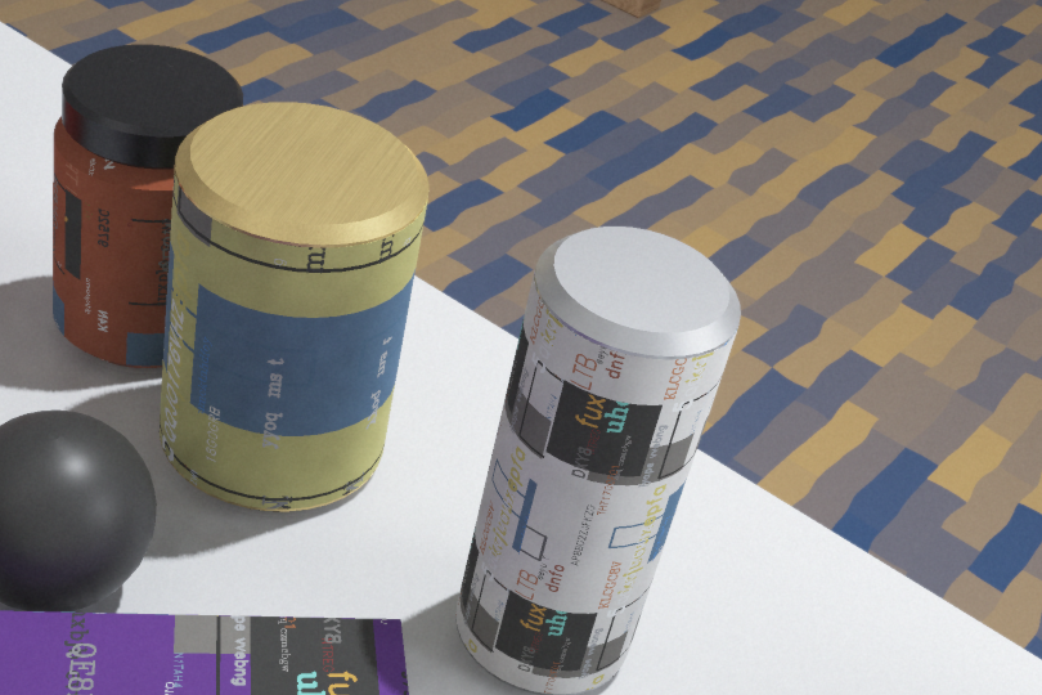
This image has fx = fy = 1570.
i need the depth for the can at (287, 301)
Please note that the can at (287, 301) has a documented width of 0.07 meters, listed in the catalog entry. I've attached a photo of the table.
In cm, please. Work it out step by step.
True span ≈ 7.0 cm (from the question)
Endpoints: (168, 297), (406, 316)
Apparent span = √((406 − 168)² + (316 − 297)²) = 239 px
Distance from the camera = focal length × true span / apparent span = 1570 × 7.0 / 239 = 46.0 cm
